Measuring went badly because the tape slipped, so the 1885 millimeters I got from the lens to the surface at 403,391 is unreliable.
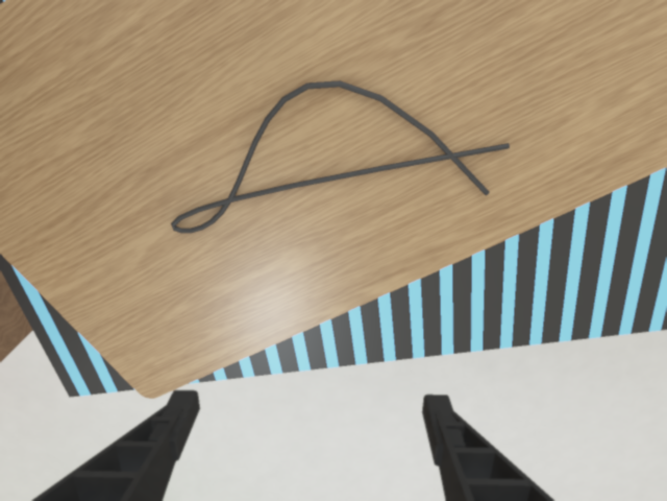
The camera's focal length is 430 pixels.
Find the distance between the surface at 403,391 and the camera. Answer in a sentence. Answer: The distance from the camera to the surface at 403,391 is 1552 millimeters.
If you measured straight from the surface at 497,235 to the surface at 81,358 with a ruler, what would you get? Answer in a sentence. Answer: In the real scene, the surface at 497,235 and the surface at 81,358 are separated by 467 millimeters, point to point.
